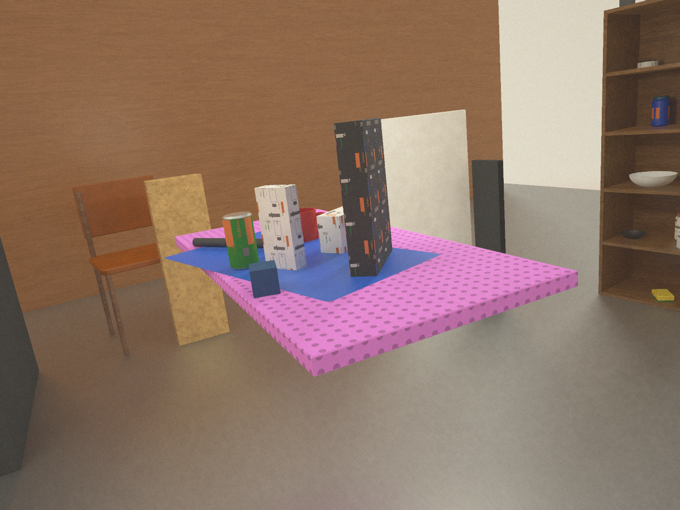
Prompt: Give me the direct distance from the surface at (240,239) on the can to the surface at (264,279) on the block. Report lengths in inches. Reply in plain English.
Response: 8.4 inches

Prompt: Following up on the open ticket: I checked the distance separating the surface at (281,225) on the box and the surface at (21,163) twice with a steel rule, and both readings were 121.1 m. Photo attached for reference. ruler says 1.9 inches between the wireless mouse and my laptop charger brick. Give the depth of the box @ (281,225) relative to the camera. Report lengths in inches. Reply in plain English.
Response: It's about 41.9 inches away.

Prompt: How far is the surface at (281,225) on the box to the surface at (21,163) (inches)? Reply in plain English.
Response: That 121.1 m doesn't fit this picture. I'd estimate 121.1 inches.

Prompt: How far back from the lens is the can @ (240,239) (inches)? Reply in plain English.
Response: About 43.6 inches from the camera.

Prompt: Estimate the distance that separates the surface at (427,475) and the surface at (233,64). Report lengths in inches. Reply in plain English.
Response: I'd say 139.4 inches.

